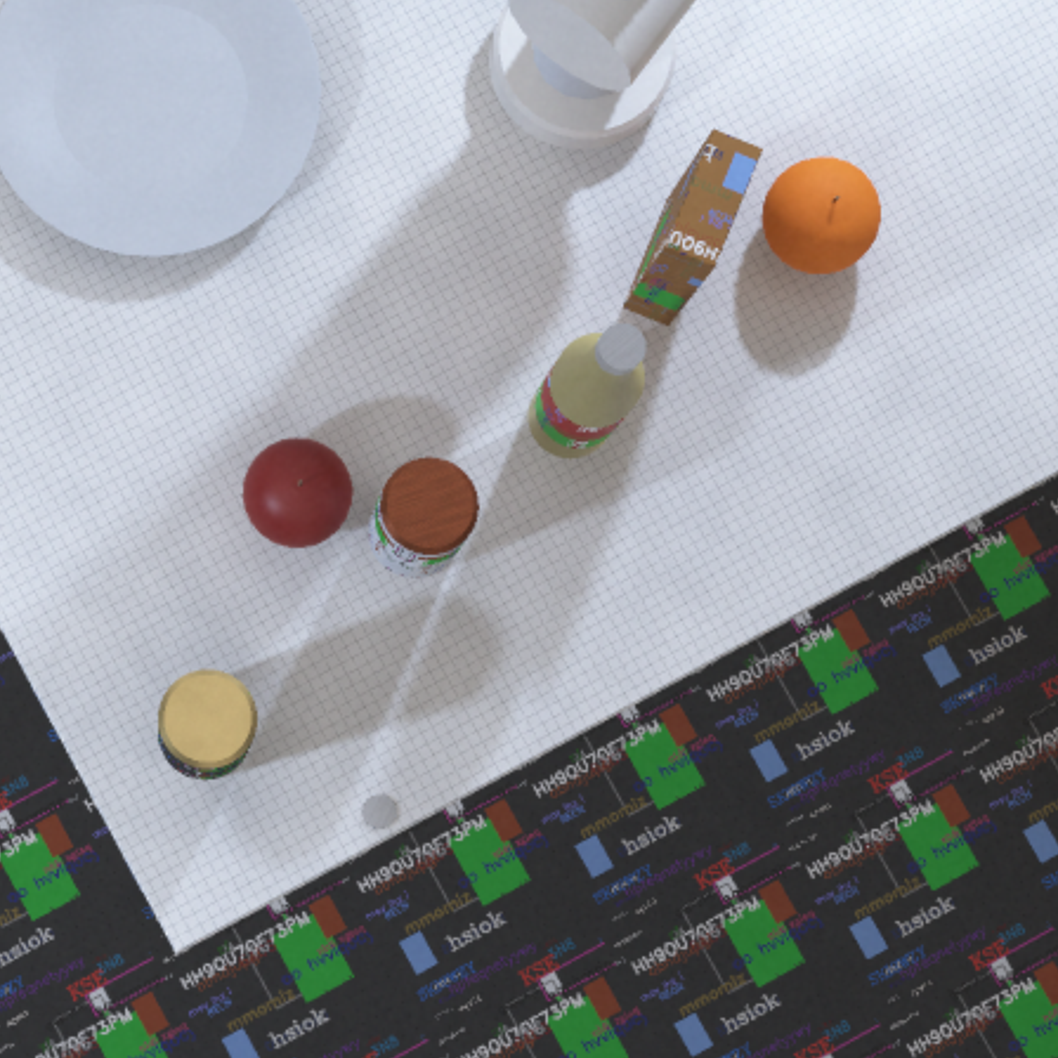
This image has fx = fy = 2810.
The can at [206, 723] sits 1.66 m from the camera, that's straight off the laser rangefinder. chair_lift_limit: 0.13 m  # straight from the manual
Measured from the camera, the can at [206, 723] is 1.66 m away.
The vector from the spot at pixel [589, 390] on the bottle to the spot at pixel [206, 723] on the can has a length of 0.3 m.
